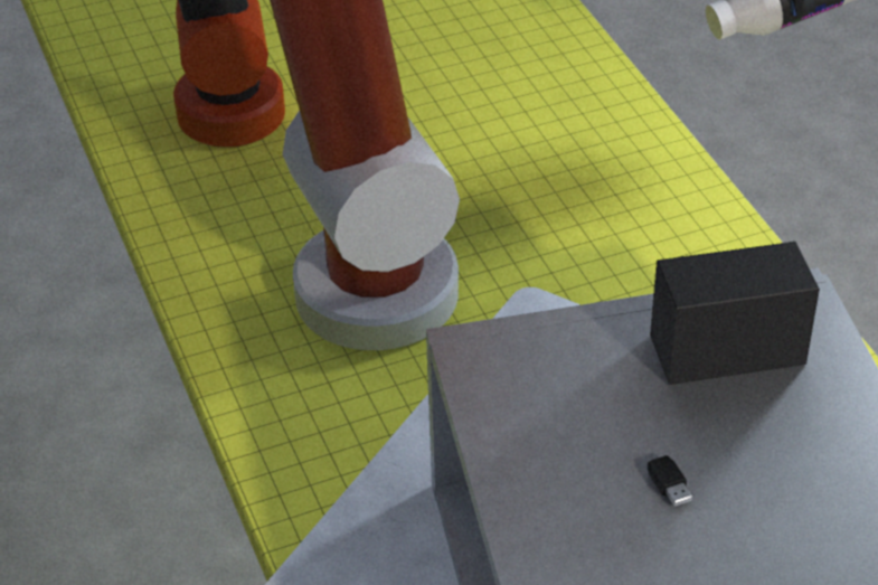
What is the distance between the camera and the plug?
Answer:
107.7 centimeters
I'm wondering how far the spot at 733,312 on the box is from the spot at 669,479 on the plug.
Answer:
11.9 centimeters
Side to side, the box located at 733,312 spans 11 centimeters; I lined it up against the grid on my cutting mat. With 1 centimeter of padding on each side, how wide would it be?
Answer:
13 centimeters
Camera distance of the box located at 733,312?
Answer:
111.4 centimeters
